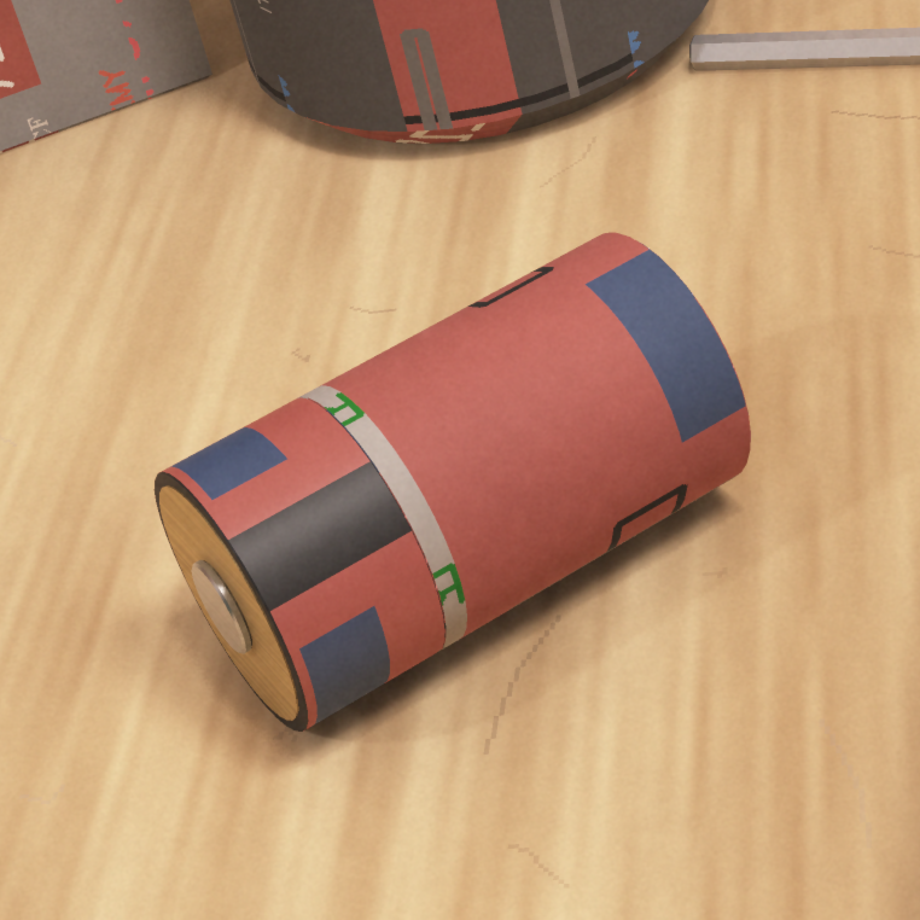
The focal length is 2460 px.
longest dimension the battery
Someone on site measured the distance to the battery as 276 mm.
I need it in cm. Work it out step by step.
Distance = 27.6 cm (given)
Endpoints: (206, 616), (710, 319)
Apparent size = √((710 − 206)² + (616 − 319)²) = 585 px
Physical size = distance × apparent size ÷ focal length = 27.6 × 585 ÷ 2460 = 6.6 cm
